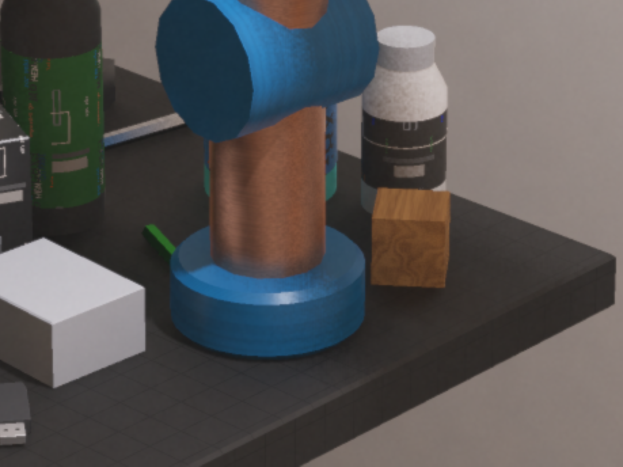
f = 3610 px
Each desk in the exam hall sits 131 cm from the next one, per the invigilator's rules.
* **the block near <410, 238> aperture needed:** 4 cm
